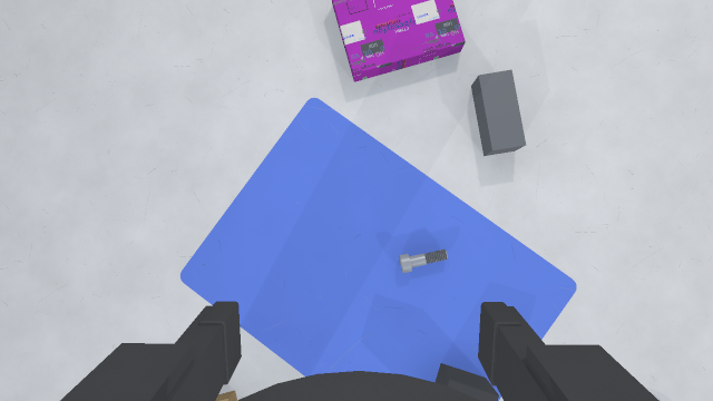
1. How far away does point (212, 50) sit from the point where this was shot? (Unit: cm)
46.9 cm
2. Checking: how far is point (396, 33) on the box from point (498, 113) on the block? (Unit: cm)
13.1 cm
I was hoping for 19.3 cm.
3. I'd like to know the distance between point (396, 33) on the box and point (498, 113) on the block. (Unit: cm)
13.1 cm
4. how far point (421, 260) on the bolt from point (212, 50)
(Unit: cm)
32.1 cm
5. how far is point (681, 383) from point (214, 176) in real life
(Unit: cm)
52.5 cm
